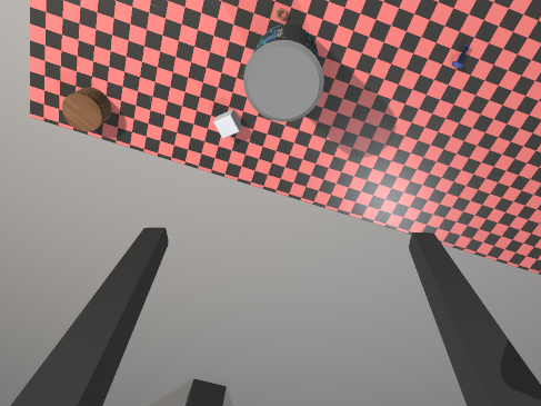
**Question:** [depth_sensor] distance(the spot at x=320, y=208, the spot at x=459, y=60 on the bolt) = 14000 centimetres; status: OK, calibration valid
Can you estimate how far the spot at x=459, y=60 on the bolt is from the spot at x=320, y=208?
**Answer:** It looks closer to 117.1 centimetres, so I'd double-check that 14000 centimetres.

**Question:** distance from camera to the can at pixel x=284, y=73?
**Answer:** ~30.5 centimetres.

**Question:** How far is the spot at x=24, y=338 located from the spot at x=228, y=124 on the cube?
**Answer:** ~221.5 centimetres.

